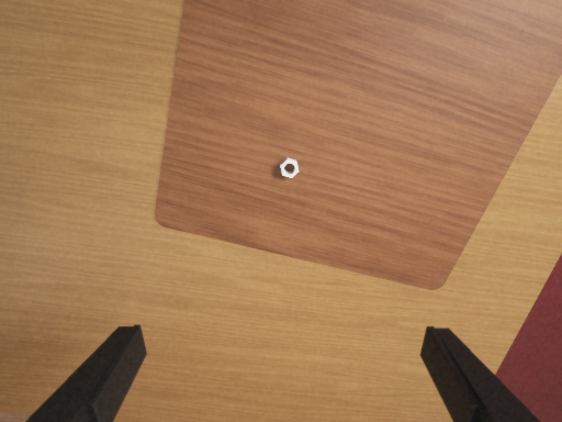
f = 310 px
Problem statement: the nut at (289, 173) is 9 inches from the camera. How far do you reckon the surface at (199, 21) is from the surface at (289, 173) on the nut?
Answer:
About 4.5 inches
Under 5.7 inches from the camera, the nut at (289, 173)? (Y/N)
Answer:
N
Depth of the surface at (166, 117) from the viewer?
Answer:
About 8.5 inches
